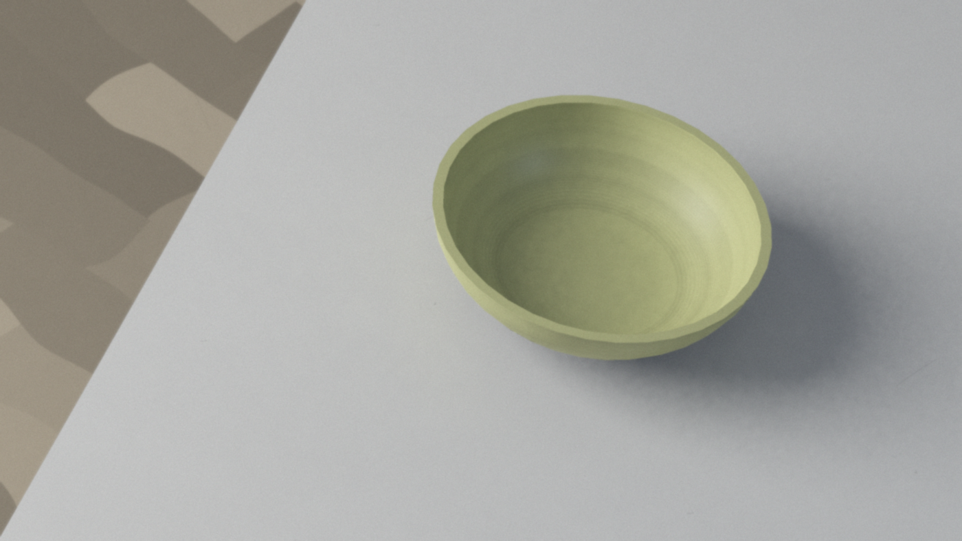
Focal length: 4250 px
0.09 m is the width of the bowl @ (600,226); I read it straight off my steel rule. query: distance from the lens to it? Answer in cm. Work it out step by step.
True size ≈ 9.0 cm, as given
Edges: (435, 227), (770, 227)
Size in pixels = 770 - 435 = 335 px
Depth = focal length × true size / size in pixels = 4250 × 9.0 / 335 = 114.2 cm
